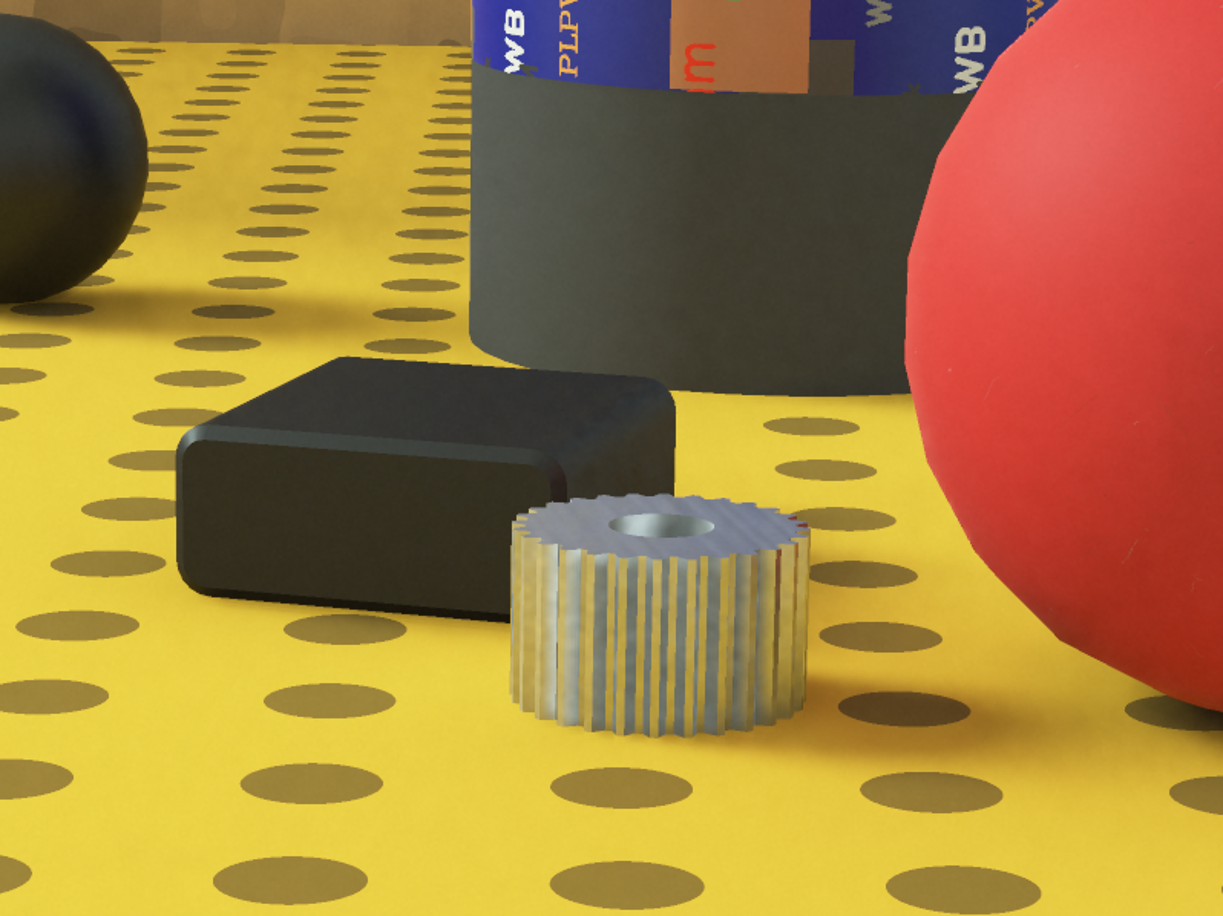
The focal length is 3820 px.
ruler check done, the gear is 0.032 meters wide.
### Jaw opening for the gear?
0.032 meters

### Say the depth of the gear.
0.404 meters

